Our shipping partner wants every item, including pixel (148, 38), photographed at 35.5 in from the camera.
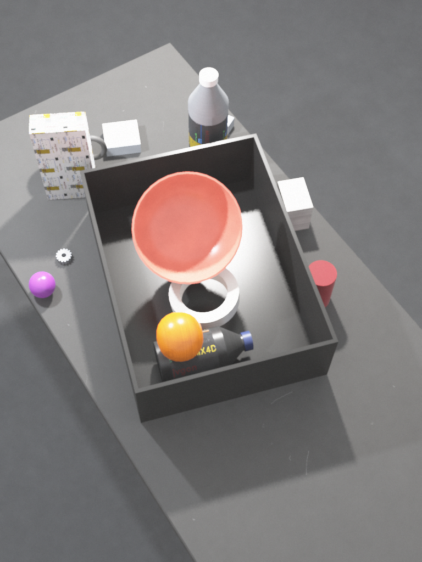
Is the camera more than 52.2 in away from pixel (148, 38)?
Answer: yes
